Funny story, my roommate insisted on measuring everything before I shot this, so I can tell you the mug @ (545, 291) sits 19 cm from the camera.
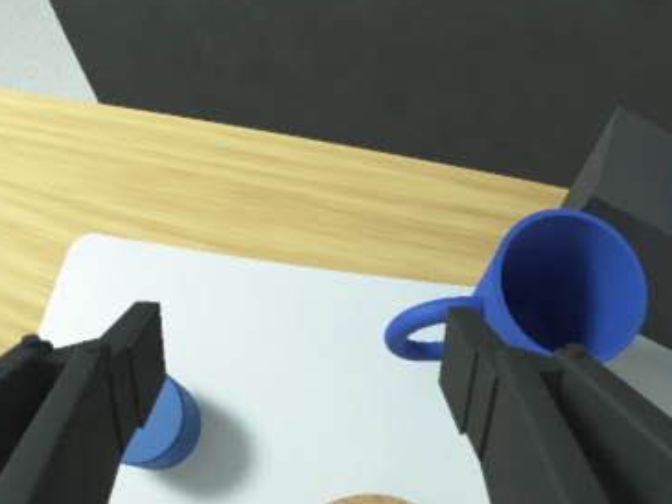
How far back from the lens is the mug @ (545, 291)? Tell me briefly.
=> The mug @ (545, 291) sits 19 cm from the camera.
